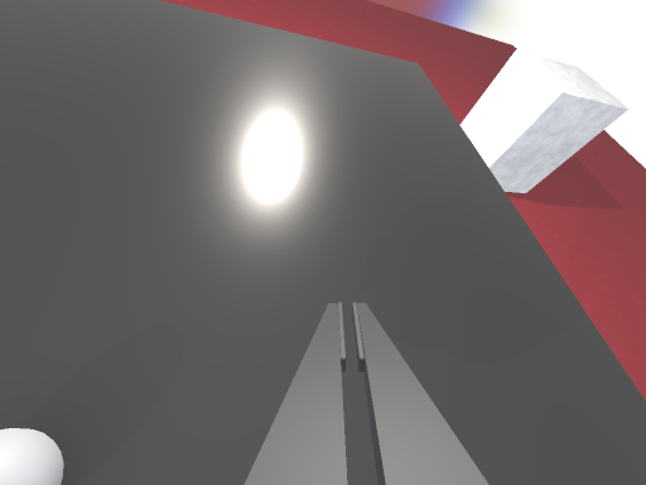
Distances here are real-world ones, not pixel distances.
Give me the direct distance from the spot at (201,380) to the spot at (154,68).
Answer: 317 mm
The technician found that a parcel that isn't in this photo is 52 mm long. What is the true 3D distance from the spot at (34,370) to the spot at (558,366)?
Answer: 350 mm
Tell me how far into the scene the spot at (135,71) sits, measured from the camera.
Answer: 291 mm
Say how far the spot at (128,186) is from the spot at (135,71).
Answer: 159 mm
